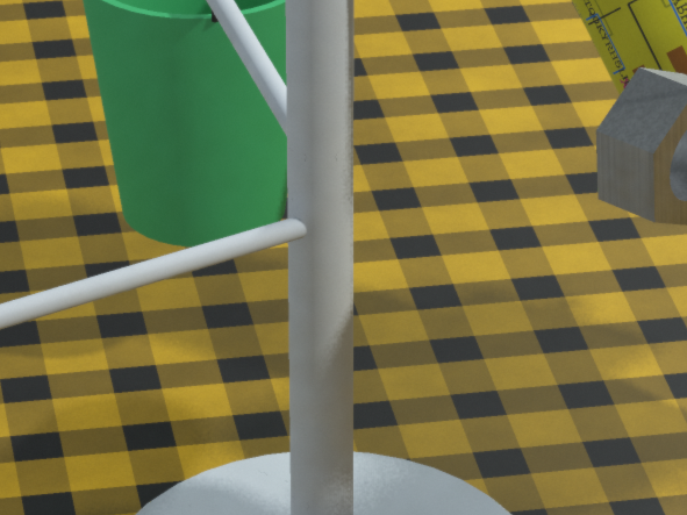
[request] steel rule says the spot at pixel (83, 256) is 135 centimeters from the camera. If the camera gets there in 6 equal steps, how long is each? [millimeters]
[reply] 225 mm.
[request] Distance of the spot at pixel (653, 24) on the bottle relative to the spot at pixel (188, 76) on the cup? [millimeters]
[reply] 156 mm.
